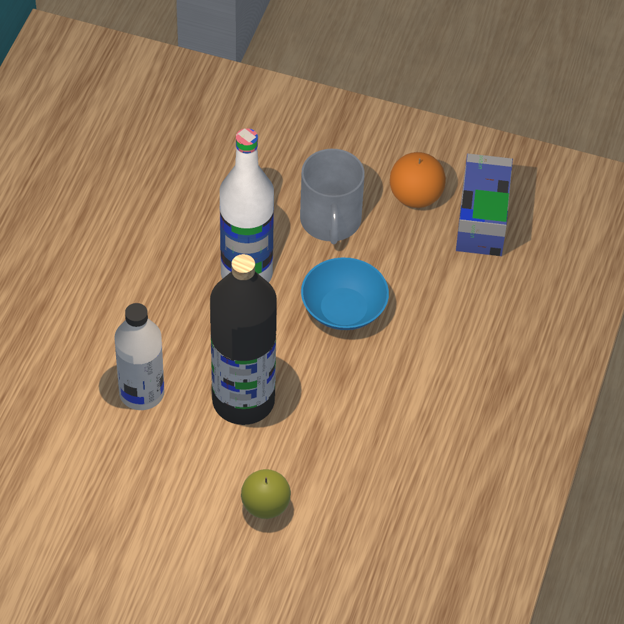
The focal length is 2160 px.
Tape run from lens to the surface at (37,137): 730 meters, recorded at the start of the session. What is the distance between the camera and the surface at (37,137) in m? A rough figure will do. Roughly 3.3 meters. The 730 meters figure must have the wrong number or unit.
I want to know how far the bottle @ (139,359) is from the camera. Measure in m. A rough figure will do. 2.9 meters
